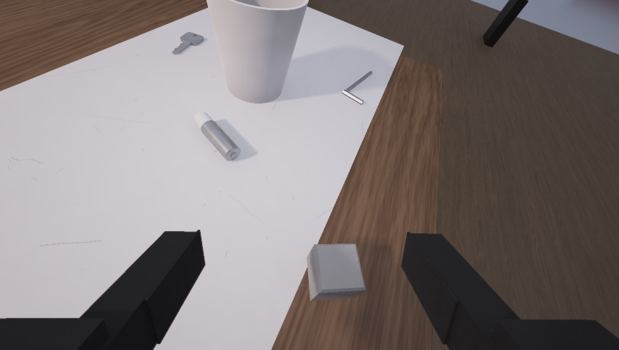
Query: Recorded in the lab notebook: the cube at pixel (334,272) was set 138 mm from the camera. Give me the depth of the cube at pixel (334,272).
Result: According to the information above, 138 mm.
